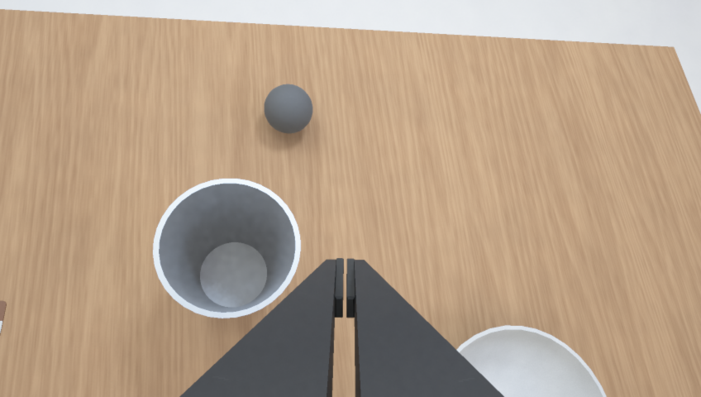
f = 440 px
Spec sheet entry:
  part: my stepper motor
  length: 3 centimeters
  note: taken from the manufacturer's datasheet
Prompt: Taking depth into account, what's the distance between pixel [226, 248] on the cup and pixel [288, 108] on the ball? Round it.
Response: 13 centimeters

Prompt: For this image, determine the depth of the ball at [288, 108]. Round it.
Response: 37 centimeters

